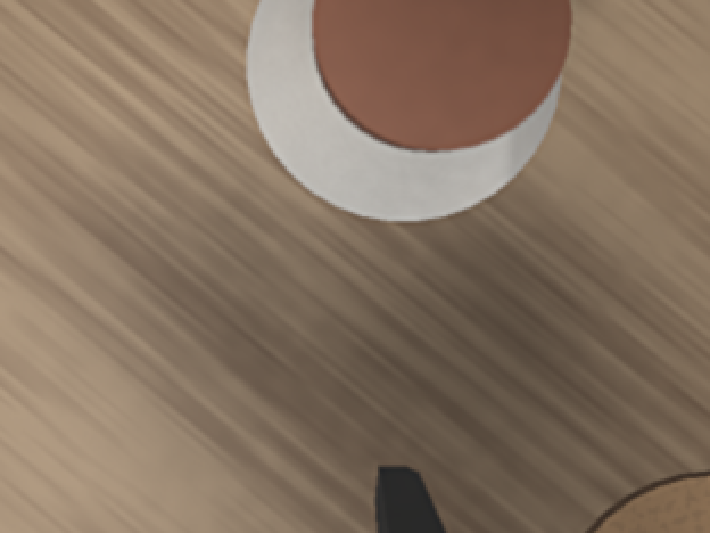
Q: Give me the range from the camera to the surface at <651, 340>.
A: 26.1 centimeters.
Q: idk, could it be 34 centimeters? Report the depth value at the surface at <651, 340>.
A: 26.1 centimeters.
